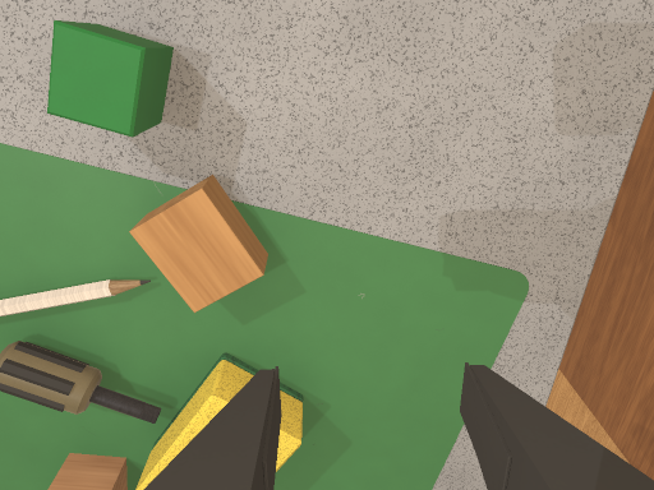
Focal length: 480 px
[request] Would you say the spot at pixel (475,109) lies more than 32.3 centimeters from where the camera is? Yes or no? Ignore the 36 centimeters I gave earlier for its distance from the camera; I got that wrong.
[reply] no
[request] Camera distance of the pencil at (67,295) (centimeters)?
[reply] 26
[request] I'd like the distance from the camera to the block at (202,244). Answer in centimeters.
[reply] 23.2
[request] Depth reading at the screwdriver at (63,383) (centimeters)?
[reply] 26.4
